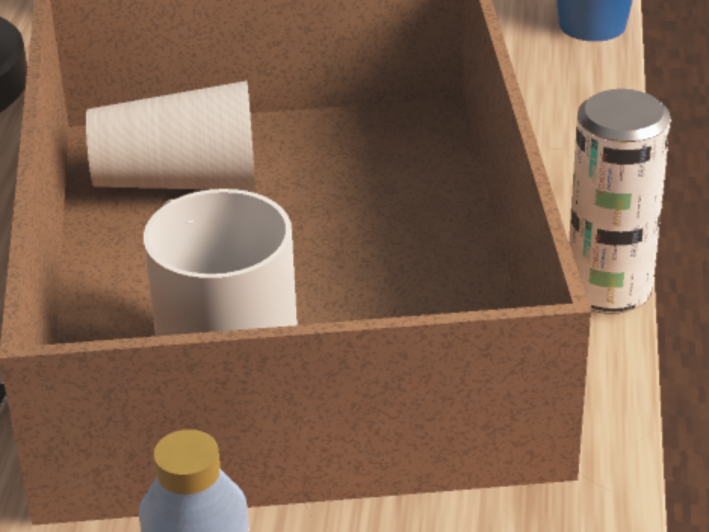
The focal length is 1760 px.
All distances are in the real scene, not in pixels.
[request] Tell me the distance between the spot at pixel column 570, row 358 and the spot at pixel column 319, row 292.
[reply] Around 232 millimeters.
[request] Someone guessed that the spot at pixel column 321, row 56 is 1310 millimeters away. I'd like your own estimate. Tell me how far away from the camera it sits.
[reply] Around 1244 millimeters.
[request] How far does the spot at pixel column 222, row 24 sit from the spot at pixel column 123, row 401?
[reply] Around 398 millimeters.
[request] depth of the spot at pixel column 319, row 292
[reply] Around 1101 millimeters.
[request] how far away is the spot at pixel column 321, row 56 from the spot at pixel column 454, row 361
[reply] Around 397 millimeters.
